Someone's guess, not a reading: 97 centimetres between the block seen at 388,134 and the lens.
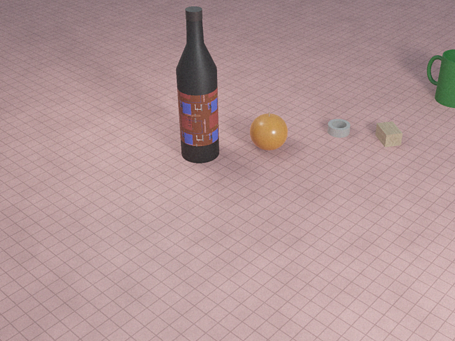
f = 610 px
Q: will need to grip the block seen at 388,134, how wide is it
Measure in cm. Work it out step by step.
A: Distance ≈ 127.7 cm
Endpoints: (376, 135), (401, 132)
Span in the image = √((401 - 376)² + (135 - 132)²) = 25 px
Physical span = distance × span in the image / focal length = 127.7 × 25 / 610 = 5.2 cm
